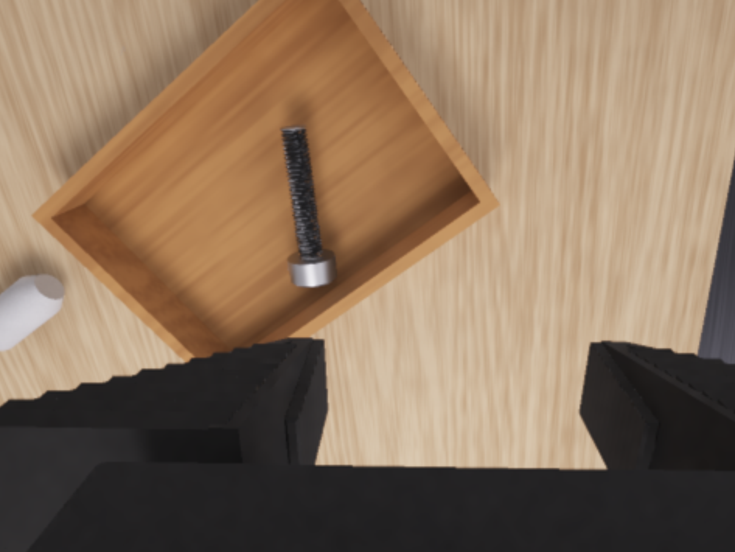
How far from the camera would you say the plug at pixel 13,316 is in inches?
Close to 8.7 in.
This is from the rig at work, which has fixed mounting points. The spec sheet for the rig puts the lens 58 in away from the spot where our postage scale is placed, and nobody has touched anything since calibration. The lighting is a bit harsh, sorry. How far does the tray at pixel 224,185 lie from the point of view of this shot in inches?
It's 8.3 in away.
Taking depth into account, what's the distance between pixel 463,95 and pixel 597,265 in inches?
3.5 in
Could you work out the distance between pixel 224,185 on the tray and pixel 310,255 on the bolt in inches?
They're about 1.7 in apart.
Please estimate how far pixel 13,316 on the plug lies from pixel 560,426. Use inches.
They're about 9.7 in apart.
